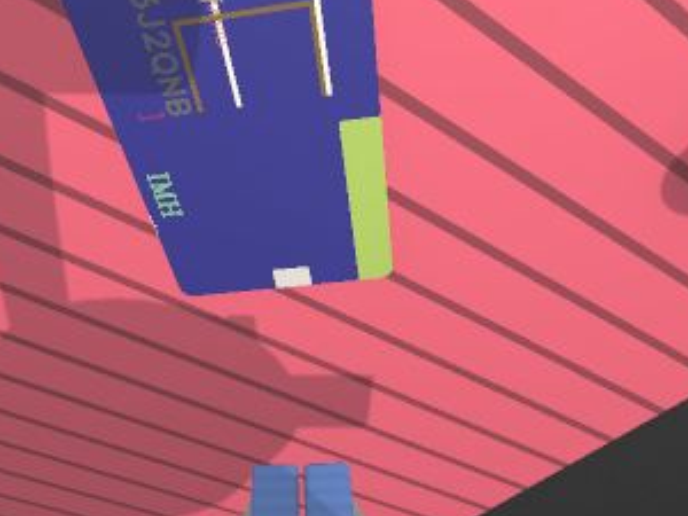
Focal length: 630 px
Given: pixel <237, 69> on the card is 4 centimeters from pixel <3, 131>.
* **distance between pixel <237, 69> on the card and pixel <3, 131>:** 4 centimeters
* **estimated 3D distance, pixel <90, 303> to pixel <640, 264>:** 11 centimeters
